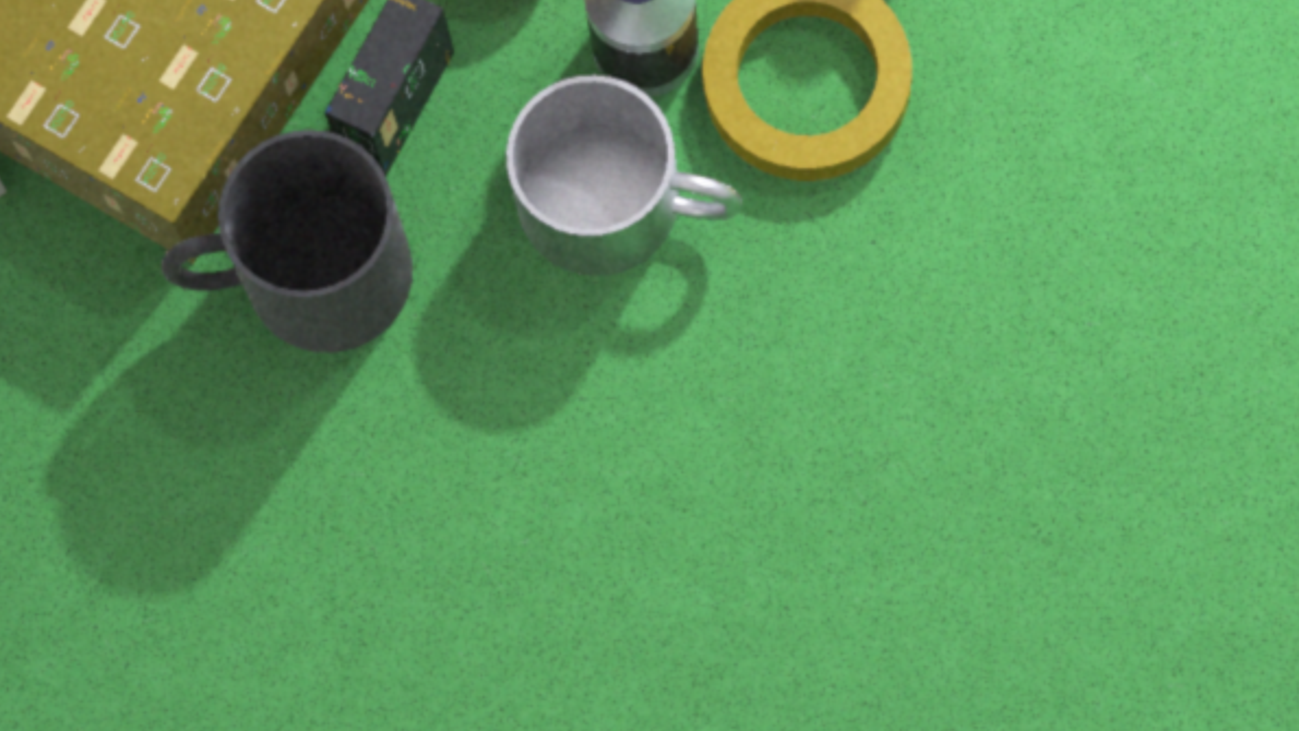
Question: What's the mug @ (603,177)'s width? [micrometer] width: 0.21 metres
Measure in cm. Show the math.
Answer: True span = 21.0 cm (from the question)
No estimate is needed, so the answer is 21.0 cm.
